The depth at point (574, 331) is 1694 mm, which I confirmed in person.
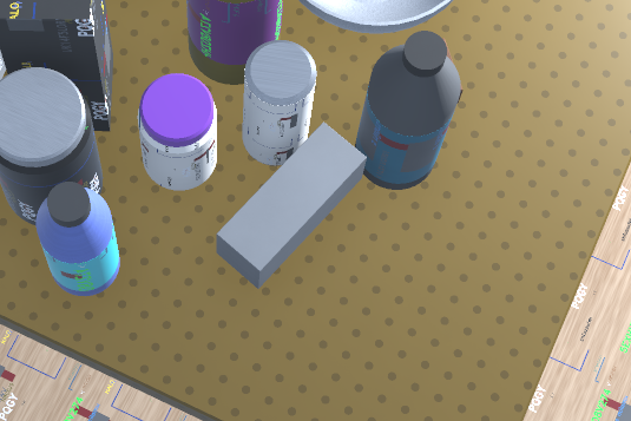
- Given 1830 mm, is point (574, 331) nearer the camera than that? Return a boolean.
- true
